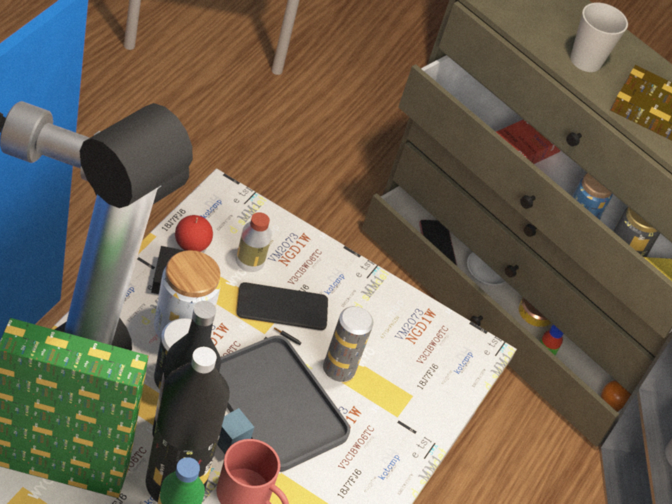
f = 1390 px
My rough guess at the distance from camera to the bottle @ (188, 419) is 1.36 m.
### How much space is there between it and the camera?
1.81 m.

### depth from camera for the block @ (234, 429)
2.03 m.

